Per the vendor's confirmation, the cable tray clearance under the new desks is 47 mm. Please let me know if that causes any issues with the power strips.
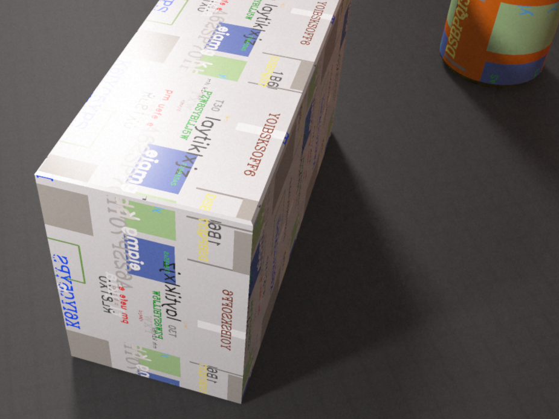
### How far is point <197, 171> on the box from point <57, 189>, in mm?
Close to 39 mm.

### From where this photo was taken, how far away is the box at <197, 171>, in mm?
It's about 217 mm away.

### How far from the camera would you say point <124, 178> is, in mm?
Approximately 213 mm.

